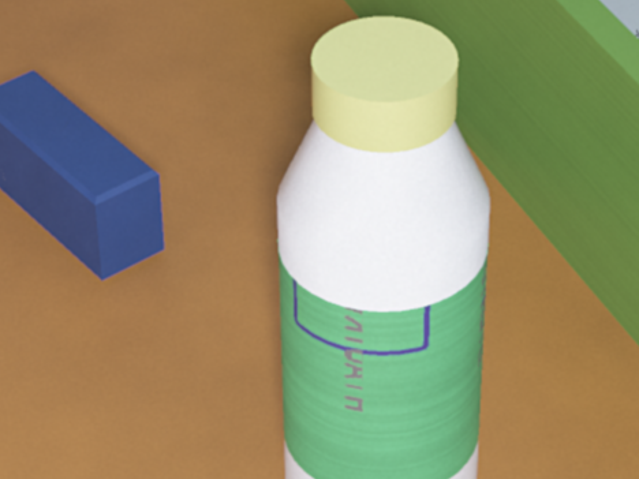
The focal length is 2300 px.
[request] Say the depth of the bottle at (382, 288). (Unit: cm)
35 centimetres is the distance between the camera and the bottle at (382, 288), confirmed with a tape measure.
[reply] 35
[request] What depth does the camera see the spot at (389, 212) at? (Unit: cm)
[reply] 34.5
